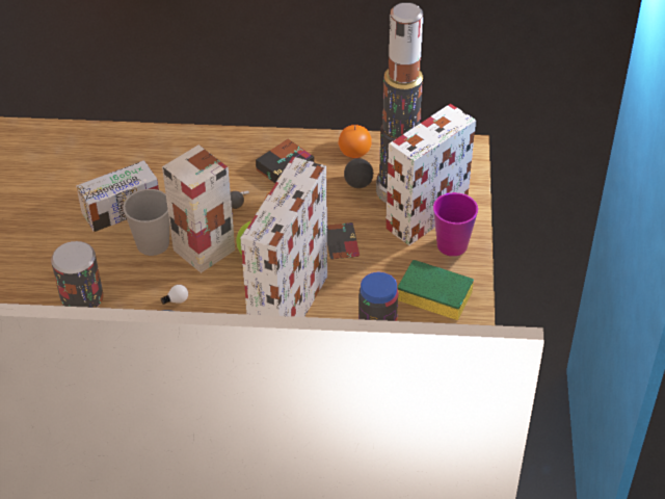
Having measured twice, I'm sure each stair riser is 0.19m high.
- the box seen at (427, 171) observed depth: 2.2m
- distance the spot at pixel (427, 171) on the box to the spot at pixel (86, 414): 0.8m
